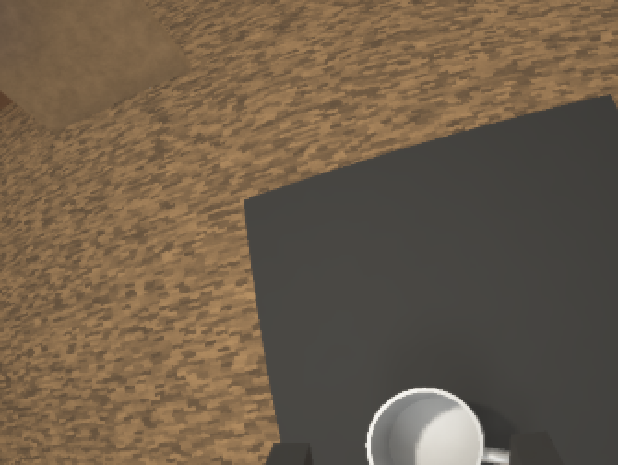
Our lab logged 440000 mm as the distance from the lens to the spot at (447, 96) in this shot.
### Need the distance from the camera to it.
440000 mm can't be right. It looks like about 1549 mm.

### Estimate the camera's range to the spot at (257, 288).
The camera is 525 mm from the spot at (257, 288).

